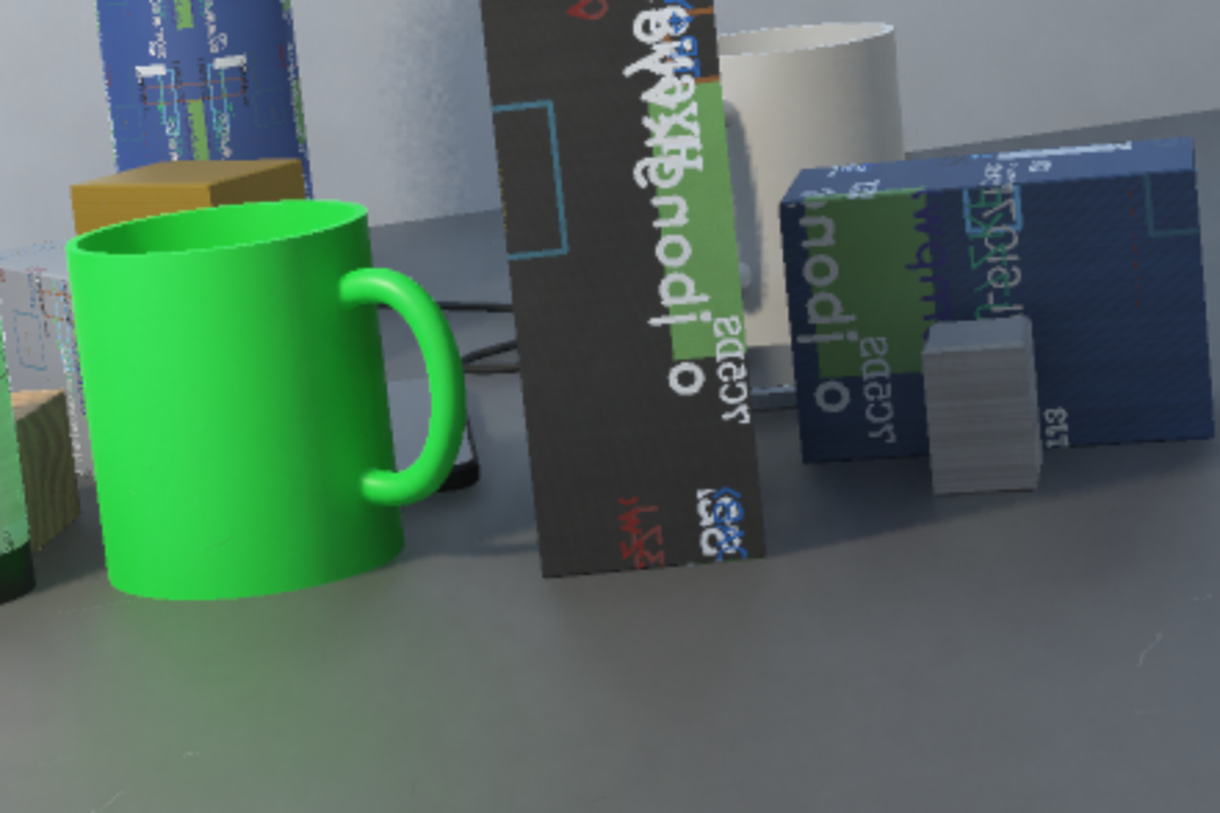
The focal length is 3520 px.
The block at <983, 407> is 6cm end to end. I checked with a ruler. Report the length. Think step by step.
Actual size ≈ 6.0 cm (your figure)
There's nothing to calculate: the length is 6.0 cm.
